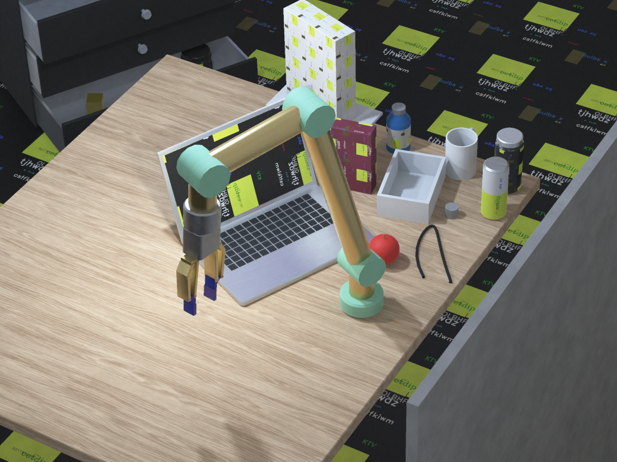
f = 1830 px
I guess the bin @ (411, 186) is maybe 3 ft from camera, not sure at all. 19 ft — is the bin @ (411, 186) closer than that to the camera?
Yes.
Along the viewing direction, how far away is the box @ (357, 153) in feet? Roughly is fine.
13 ft.
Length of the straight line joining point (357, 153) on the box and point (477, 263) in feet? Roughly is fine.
1 ft.
